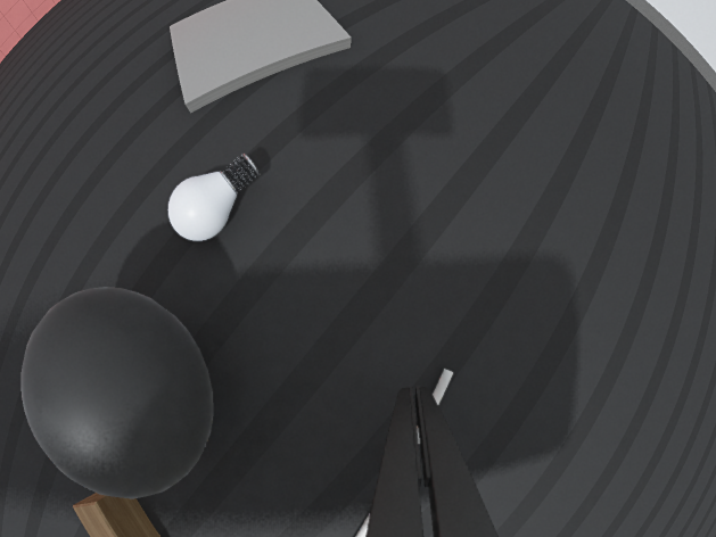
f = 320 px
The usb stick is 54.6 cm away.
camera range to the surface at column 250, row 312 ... 11.6 cm
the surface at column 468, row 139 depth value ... 13.4 cm
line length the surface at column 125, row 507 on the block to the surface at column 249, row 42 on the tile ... 23.6 cm
